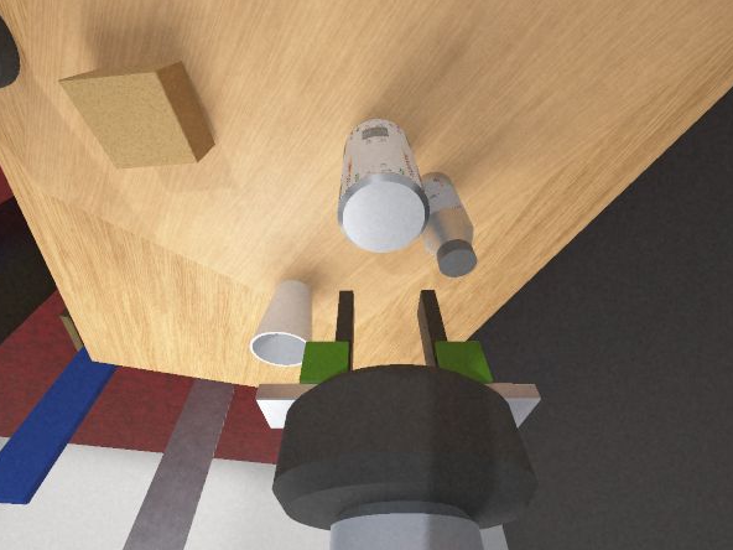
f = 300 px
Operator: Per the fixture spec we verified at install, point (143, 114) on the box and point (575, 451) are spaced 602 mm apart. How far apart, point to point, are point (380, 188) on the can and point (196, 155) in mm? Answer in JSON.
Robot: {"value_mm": 138}
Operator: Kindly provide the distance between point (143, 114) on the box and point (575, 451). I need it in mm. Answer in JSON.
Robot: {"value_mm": 602}
